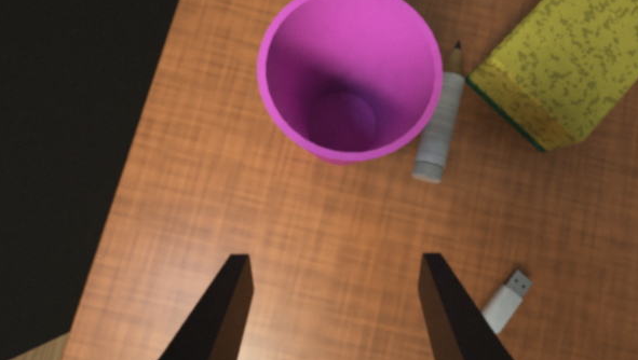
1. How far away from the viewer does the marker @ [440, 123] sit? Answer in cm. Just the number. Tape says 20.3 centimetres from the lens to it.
20.3
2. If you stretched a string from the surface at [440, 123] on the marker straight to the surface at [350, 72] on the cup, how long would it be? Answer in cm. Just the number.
6.1
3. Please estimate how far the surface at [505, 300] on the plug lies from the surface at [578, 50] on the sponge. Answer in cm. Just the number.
15
